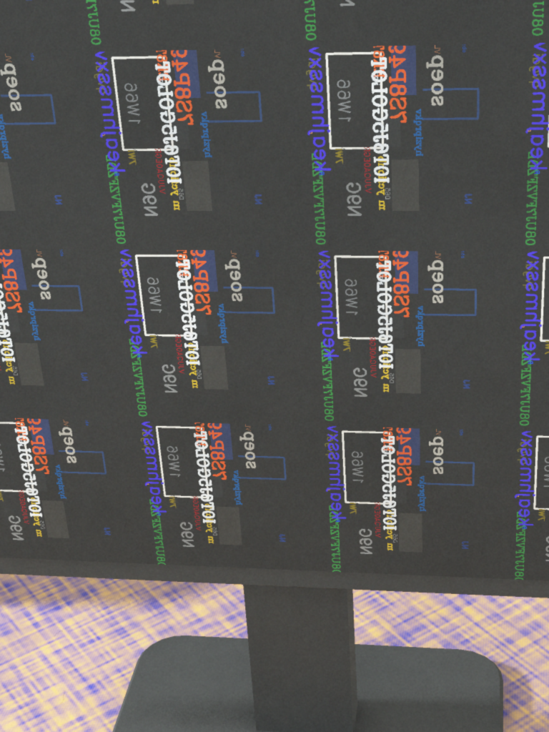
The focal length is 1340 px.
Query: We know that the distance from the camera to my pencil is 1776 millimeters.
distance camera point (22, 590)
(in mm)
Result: The camera is 897 millimeters from point (22, 590).
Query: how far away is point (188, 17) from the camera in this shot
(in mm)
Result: Its depth is about 553 millimeters.
